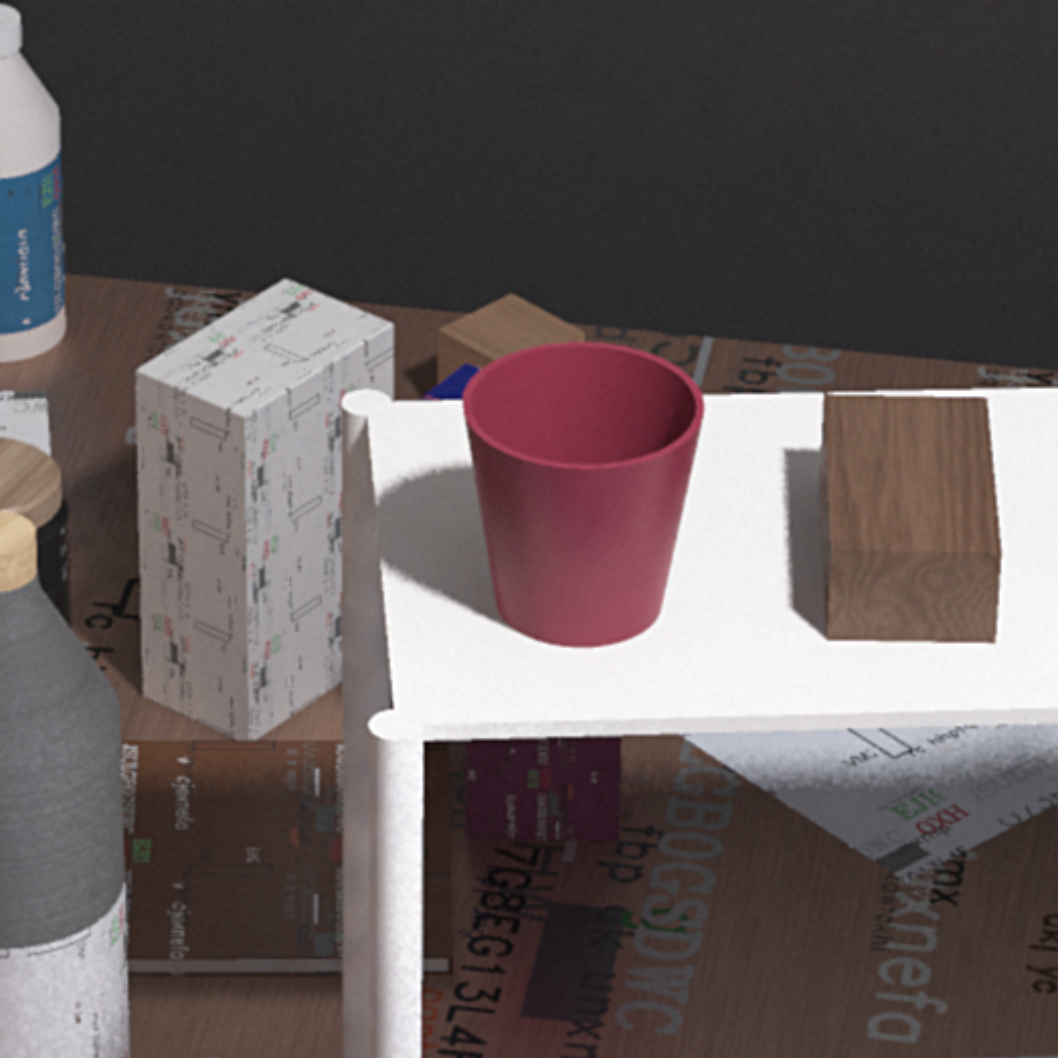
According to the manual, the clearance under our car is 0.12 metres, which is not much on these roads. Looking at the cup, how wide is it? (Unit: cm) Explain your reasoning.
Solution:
Distance from the camera ≈ 224.6 cm
Endpoints: (474, 473), (681, 514)
Size in the image = √((681 - 474)² + (514 - 473)²) = 211 px
Focal length ≈ 6440 px
Physical size = distance from the camera × size in the image / focal length = 224.6 × 211 / 6440 = 7.4 cm
